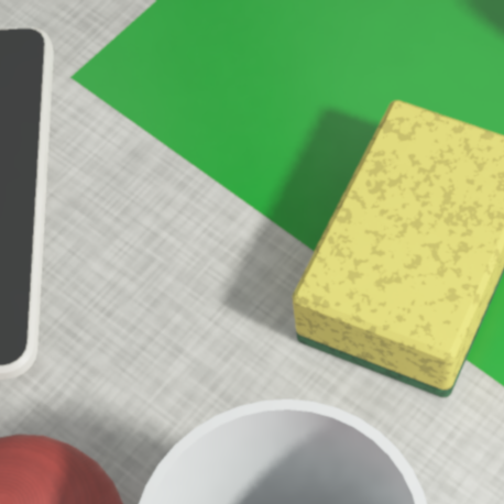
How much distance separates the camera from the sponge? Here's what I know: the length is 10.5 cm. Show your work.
Actual size ~ 10.5 cm, as given
Edges: (362, 366), (467, 124)
Size in the image = sqrt((467 - 362)**2 + (366 - 124)**2) = 264 px
Focal length ~ 1400 px
Depth = focal length * actual size / size in the image = 1400 * 10.5 / 264 = 55.7 cm
